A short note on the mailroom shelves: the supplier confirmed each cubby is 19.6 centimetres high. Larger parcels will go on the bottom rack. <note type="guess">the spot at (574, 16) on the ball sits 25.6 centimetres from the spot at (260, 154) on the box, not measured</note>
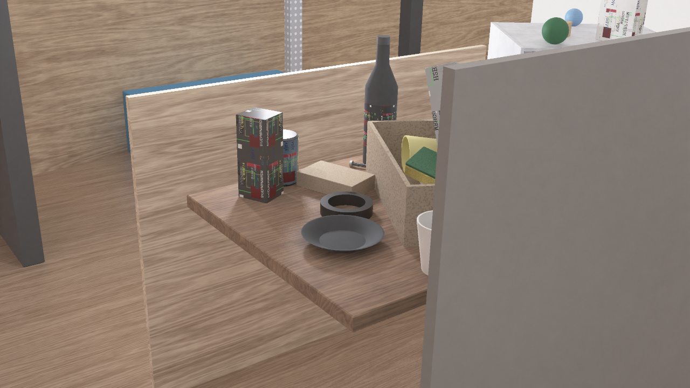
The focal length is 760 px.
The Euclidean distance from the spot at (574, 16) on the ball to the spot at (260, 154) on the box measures 84.5 centimetres.
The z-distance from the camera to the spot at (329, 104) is 209.8 centimetres.
